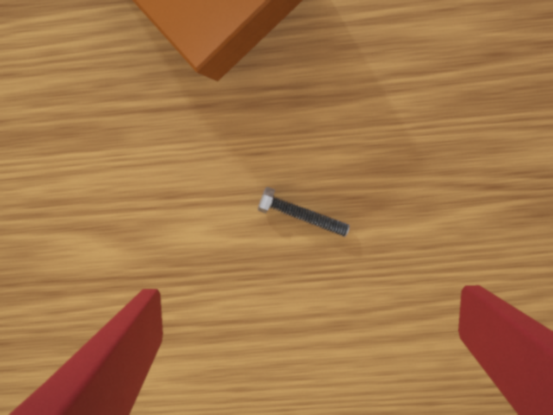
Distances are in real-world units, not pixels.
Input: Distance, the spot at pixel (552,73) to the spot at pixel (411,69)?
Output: 1.8 inches.
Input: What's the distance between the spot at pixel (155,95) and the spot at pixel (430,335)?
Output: 5.1 inches.
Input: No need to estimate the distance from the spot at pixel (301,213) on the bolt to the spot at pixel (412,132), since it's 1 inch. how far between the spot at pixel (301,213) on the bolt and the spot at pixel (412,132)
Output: 1 inch.
